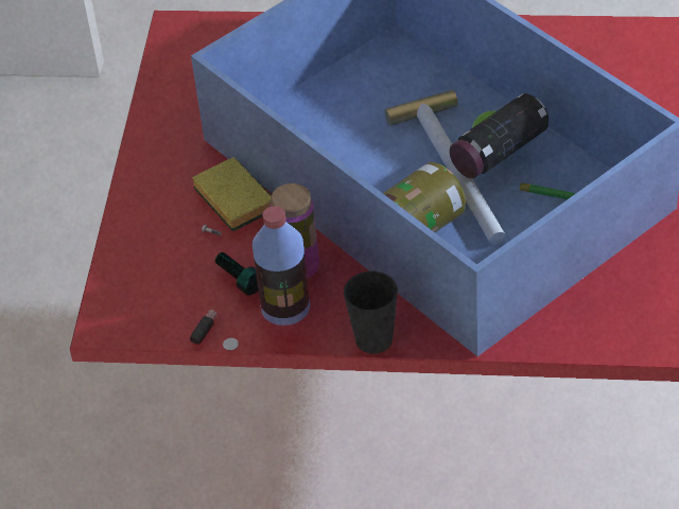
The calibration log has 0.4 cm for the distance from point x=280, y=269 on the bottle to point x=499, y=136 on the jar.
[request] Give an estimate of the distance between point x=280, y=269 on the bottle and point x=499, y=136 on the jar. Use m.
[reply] I think there's been a mix-up: it looks like 0.4 meters, not 0.4 cm.
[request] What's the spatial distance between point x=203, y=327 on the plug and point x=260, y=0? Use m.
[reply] approx. 1.81 meters
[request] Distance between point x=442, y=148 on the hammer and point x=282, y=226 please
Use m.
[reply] approx. 0.39 meters
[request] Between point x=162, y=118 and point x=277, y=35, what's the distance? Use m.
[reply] approx. 0.23 meters
